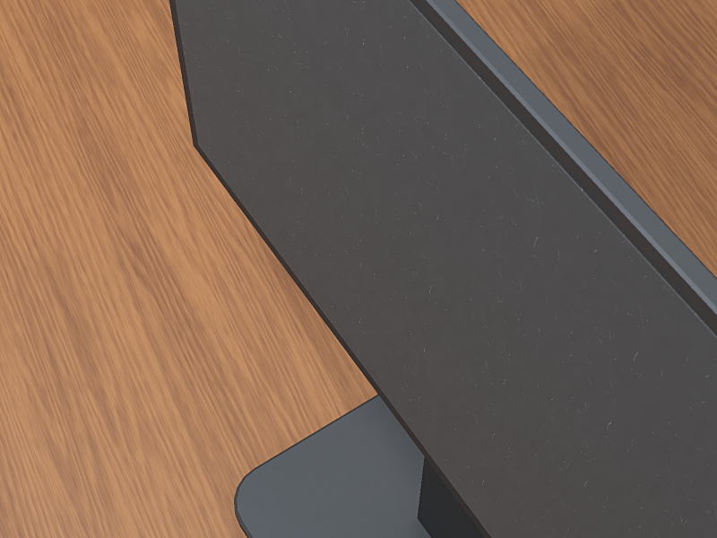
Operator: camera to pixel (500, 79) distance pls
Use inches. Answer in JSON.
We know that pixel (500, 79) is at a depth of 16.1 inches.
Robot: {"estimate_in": 16.1}
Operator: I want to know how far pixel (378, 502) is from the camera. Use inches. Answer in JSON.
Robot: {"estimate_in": 31.6}
